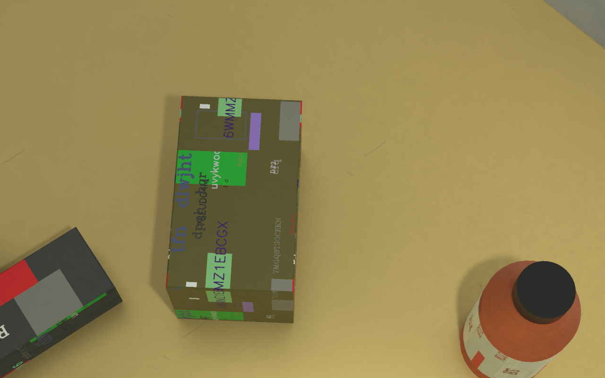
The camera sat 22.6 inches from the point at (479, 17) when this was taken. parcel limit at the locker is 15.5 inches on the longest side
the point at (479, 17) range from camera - 22.6 inches
